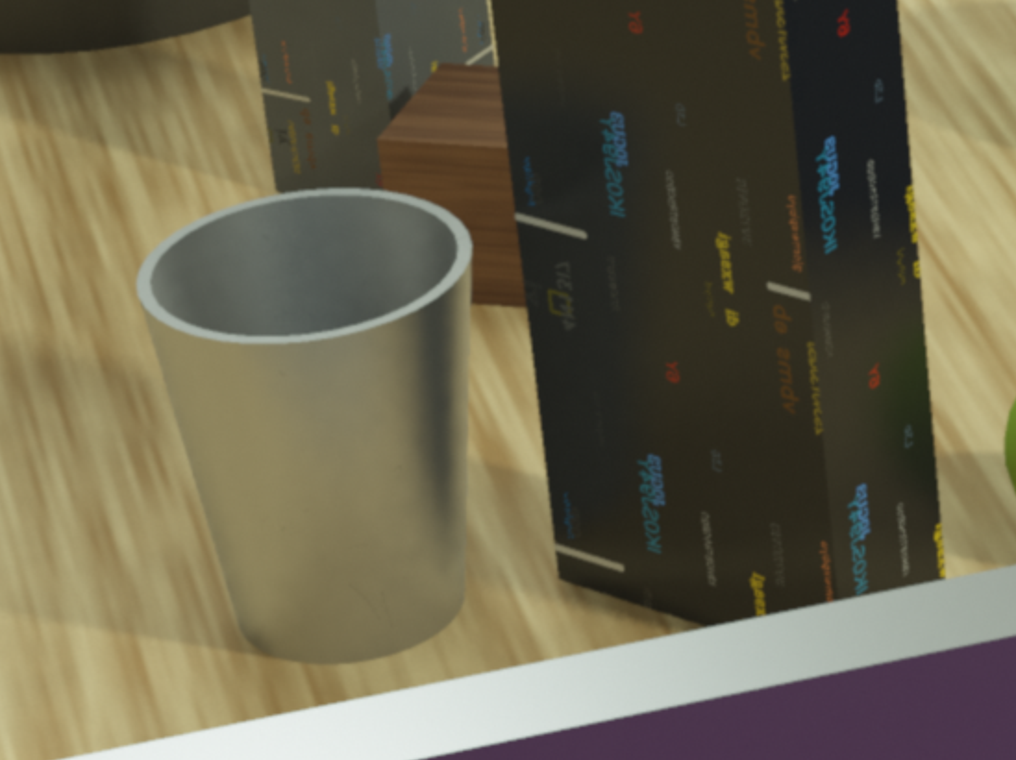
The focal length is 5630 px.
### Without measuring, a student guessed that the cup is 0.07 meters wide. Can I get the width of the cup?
Edge to edge, the cup spans 0.06 meters.

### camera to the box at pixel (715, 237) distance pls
The box at pixel (715, 237) has a depth from the camera of 1.2 meters.

